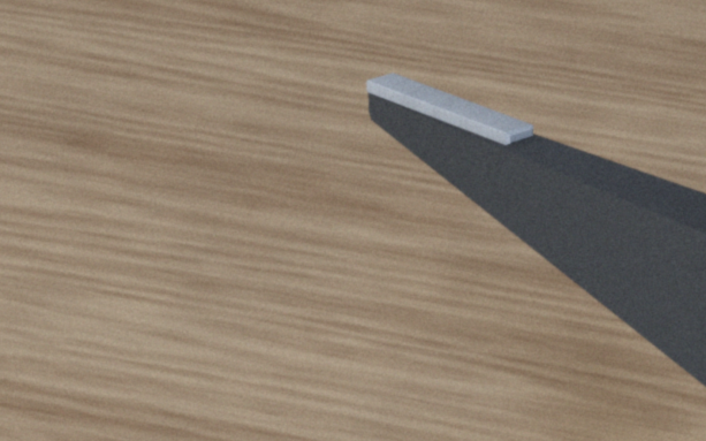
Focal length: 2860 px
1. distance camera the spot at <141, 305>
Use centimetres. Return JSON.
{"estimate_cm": 167.7}
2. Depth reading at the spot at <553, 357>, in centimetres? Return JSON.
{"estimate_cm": 160.4}
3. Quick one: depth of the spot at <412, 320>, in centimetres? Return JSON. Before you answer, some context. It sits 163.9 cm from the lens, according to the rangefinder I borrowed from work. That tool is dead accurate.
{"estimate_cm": 163.9}
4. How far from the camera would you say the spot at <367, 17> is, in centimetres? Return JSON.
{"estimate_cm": 183}
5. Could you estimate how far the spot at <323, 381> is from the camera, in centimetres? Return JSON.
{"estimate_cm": 161.5}
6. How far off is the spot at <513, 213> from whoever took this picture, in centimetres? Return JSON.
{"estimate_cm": 39.8}
